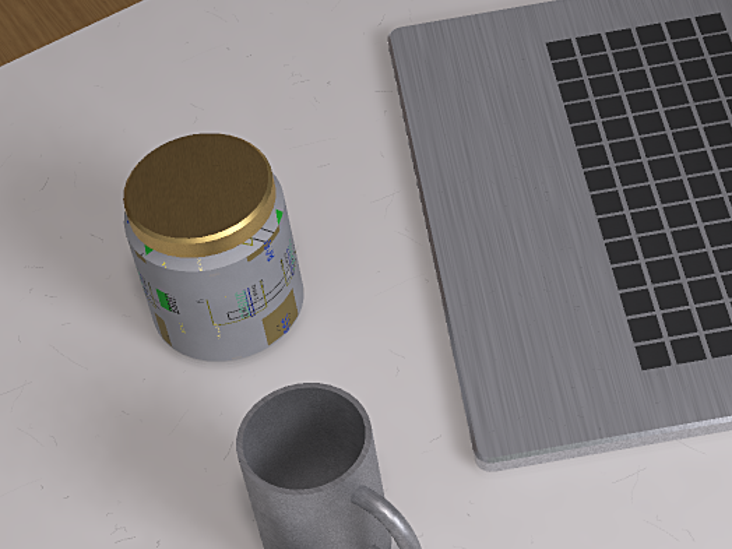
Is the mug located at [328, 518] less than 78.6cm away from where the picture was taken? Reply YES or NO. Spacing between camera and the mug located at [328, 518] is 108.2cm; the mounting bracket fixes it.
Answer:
NO
